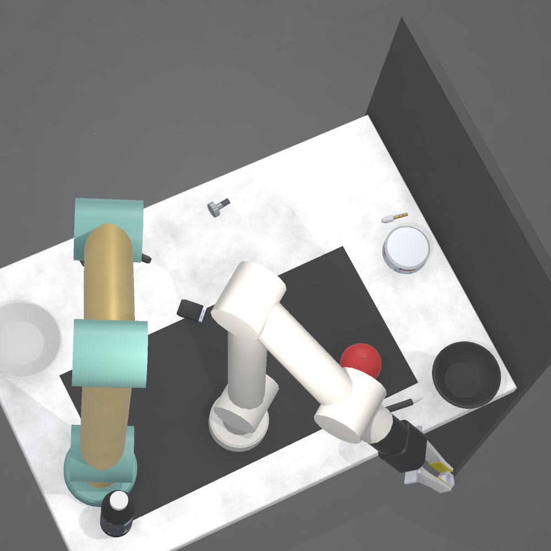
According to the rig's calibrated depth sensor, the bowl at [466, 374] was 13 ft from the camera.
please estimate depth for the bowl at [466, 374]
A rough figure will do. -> The depth is 13 ft.
